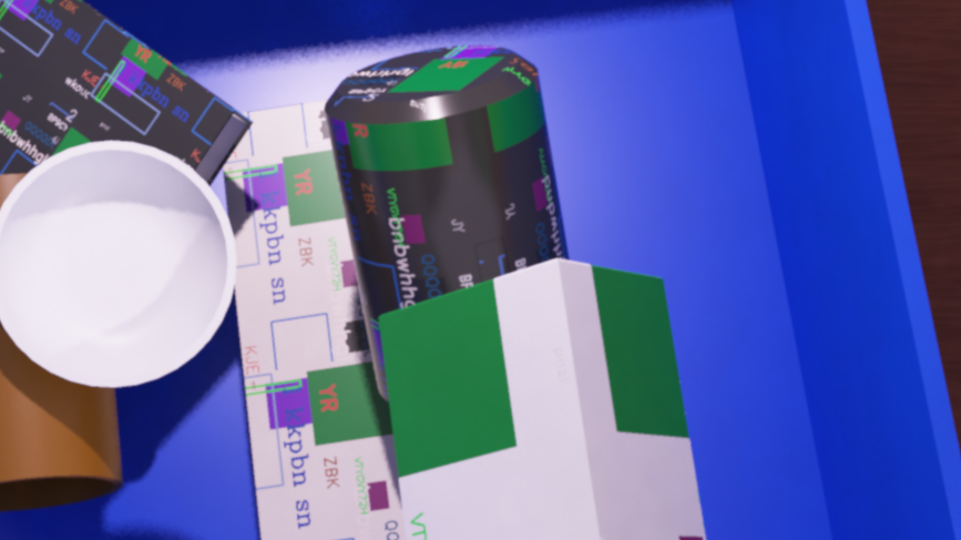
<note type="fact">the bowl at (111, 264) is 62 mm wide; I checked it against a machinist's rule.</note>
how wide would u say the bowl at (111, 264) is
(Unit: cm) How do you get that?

Real size ~ 6.2 cm (your figure)
There's nothing to calculate: the width is 6.2 cm.
